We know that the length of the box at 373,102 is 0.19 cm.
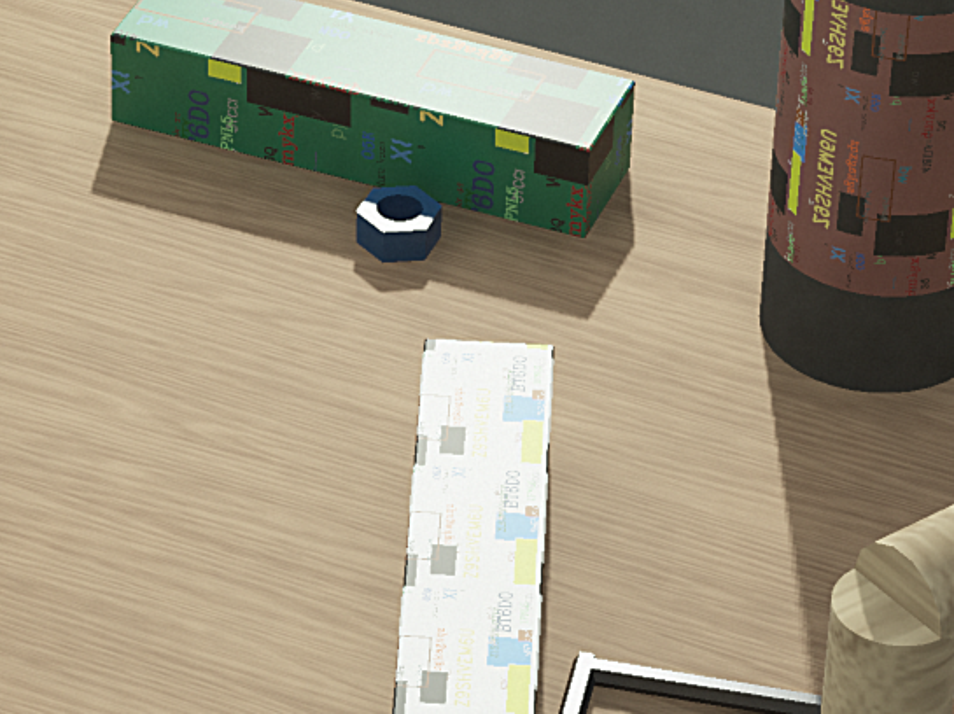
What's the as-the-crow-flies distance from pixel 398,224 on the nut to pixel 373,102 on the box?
roughly 0.05 metres
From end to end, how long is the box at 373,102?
0.19 cm can't be right. It looks like about 0.19 metres.
